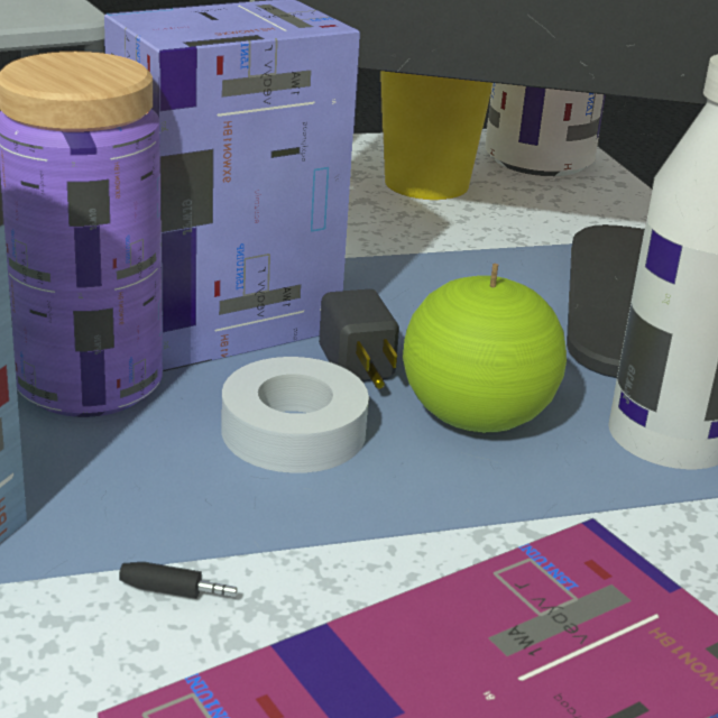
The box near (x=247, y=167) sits 53 cm from the camera.
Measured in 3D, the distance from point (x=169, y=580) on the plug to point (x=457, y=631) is 11 cm.
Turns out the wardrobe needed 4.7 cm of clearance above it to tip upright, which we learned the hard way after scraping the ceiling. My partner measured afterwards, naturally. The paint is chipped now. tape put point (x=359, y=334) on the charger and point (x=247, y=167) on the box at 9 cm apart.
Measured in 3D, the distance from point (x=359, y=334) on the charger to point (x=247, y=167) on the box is 9 cm.
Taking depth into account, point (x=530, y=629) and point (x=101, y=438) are 22 cm apart.
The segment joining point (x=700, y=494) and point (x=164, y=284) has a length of 25 cm.
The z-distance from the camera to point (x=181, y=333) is 56 cm.
